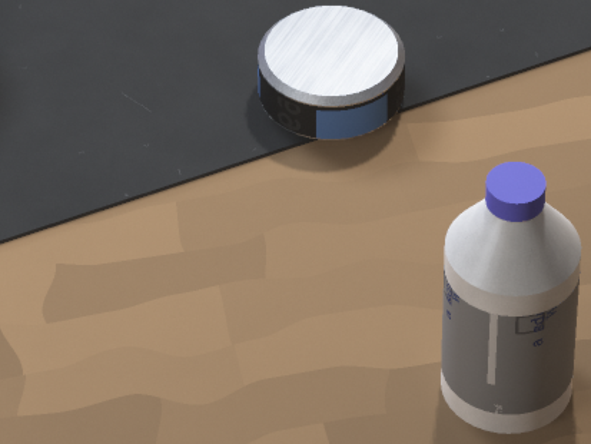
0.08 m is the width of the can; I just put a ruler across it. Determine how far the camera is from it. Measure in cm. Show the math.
Actual span ≈ 8.0 cm (as stated)
Edges: (258, 73), (404, 73)
Span in pixels = 404 − 258 = 146 px
Focal length ≈ 3320 px
Distance from the camera = focal length × actual span / span in pixels = 3320 × 8.0 / 146 = 181.9 cm
